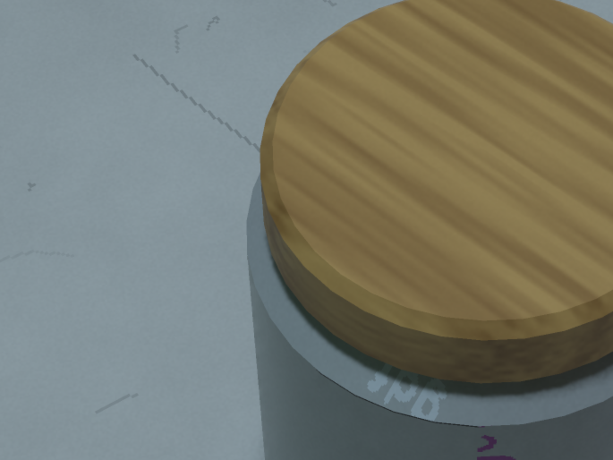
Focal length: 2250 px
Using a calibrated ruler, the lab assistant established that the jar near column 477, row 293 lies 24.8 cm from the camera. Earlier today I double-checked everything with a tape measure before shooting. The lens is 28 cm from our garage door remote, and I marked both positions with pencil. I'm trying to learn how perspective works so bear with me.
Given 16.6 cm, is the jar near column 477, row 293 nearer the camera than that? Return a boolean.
False
